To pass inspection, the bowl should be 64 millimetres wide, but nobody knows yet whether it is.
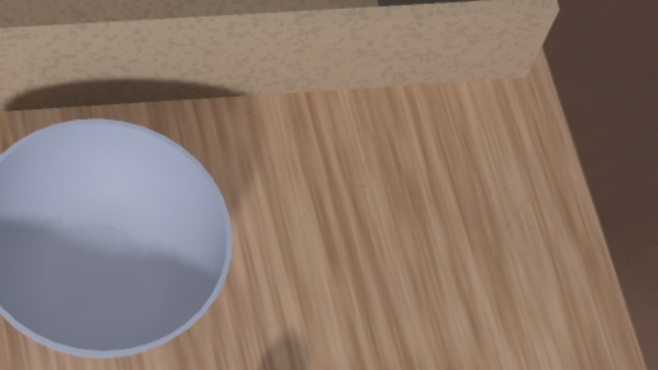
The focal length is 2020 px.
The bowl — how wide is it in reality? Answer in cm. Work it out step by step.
Distance ~ 107.8 cm
Endpoints: (10, 148), (189, 326)
Size in pixels = sqrt((189 - 10)**2 + (326 - 148)**2) = 252 px
Real size = distance * size in pixels / focal length = 107.8 * 252 / 2020 = 13.4 cm
